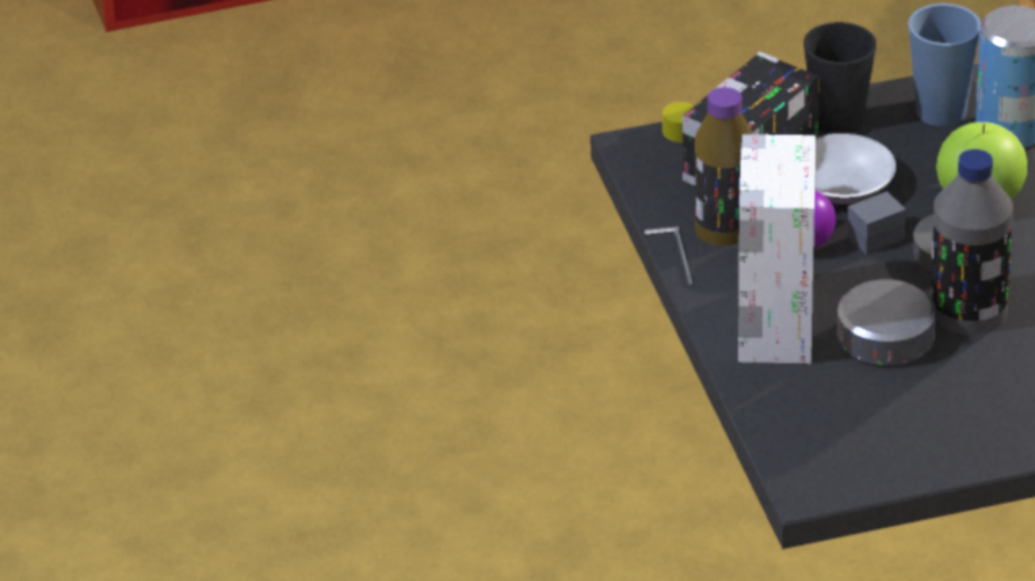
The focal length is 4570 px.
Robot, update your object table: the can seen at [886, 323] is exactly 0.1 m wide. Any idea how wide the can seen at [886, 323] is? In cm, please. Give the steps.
Actual size = 10.0 cm (given)
So the width is 10.0 cm.
